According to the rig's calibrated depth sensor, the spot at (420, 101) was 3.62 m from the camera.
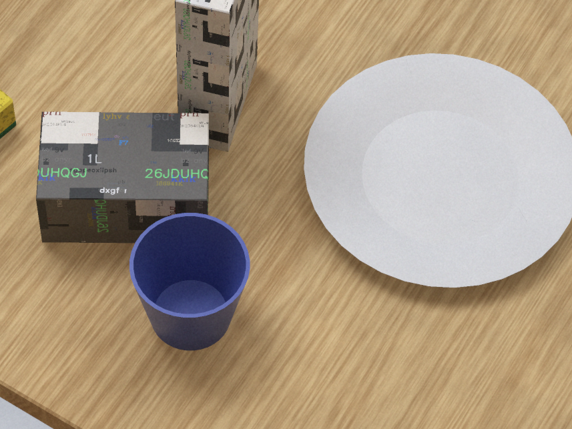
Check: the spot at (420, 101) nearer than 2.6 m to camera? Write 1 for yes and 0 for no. 0
